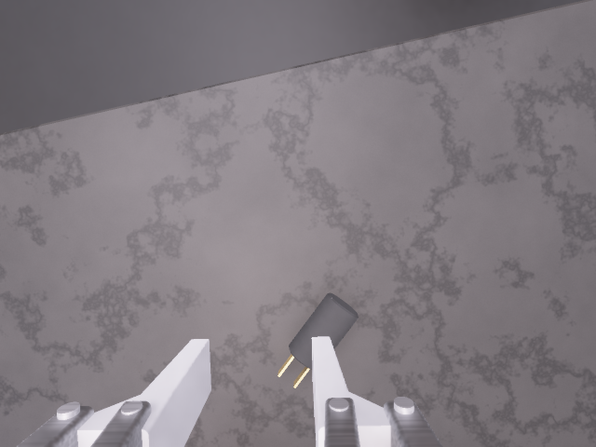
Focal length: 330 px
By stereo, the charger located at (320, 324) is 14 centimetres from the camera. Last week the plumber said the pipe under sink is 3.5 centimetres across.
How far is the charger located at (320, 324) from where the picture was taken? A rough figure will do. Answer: 14 centimetres.
